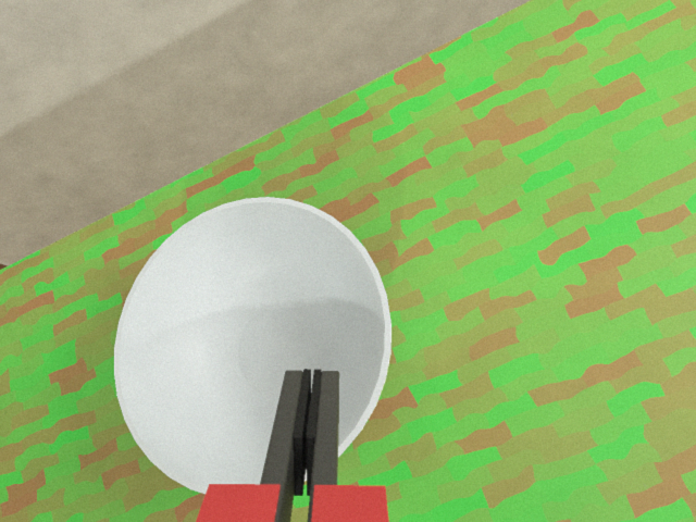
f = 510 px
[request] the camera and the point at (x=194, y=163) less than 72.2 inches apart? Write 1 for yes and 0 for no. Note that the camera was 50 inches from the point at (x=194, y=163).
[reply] 1
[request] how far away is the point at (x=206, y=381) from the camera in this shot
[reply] 16.5 inches
